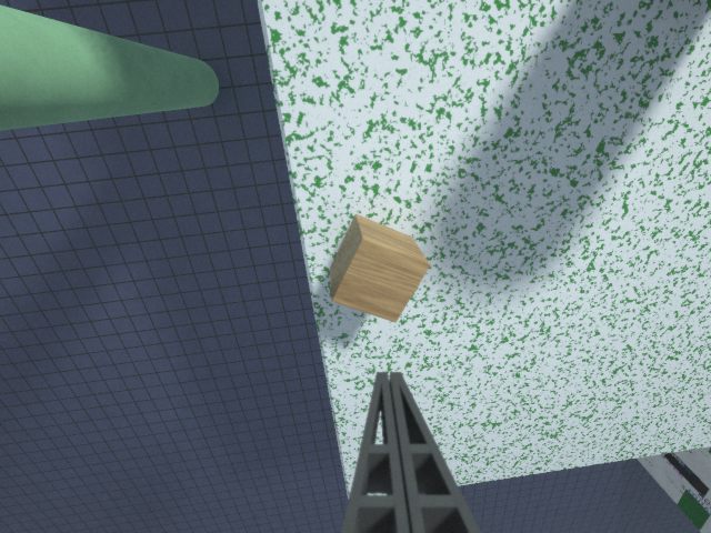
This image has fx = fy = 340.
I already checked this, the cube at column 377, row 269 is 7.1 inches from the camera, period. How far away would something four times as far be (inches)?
28.4 inches
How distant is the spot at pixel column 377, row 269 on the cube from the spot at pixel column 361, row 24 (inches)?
4.7 inches
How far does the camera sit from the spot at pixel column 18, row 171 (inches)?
34.7 inches
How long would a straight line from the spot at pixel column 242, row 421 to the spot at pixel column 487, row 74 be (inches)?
58.1 inches
